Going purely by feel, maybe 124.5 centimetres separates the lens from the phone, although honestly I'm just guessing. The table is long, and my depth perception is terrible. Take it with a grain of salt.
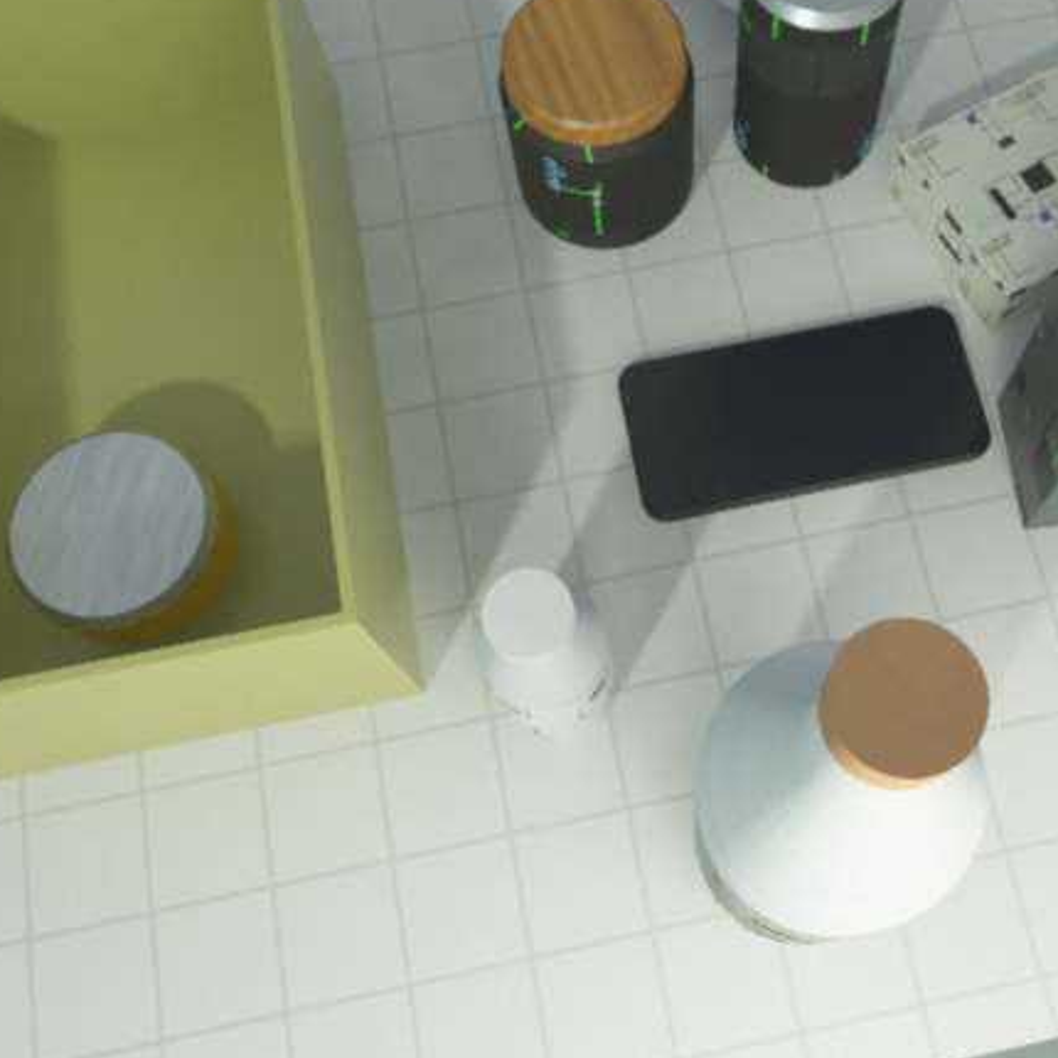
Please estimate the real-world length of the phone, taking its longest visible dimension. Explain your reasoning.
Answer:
Depth ~ 58.6 cm
Endpoints: (631, 446), (974, 377)
Apparent size = sqrt((974 - 631)**2 + (446 - 377)**2) = 350 px
Focal length ~ 1360 px
True size = depth * apparent size / focal length = 58.6 * 350 / 1360 = 15.1 cm
